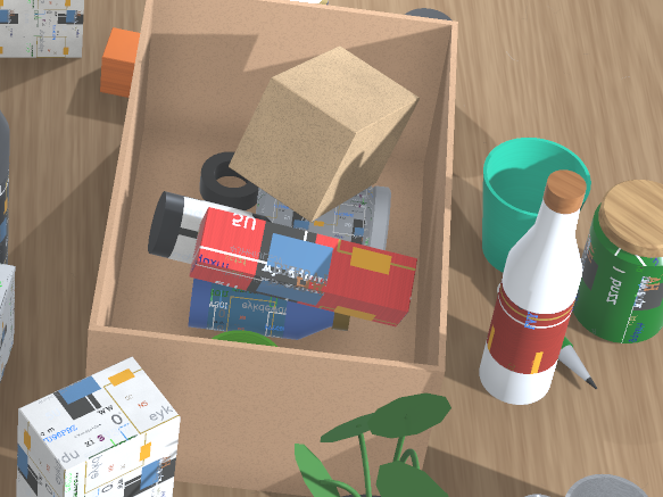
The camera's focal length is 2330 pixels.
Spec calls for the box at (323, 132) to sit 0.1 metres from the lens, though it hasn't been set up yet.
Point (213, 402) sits 1.73 metres from the camera.
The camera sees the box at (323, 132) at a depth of 1.81 metres.
